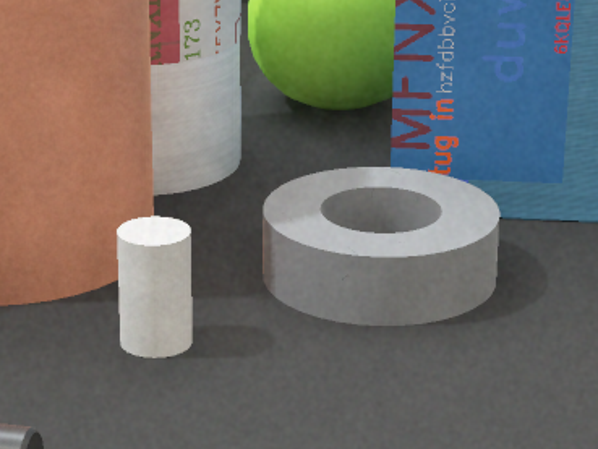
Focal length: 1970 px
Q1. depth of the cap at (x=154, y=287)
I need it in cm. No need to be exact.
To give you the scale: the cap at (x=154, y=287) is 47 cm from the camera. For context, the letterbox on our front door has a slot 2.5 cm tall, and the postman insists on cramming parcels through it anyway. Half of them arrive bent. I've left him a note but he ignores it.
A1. 47 cm

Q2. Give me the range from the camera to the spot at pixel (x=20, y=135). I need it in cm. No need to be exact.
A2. 49 cm

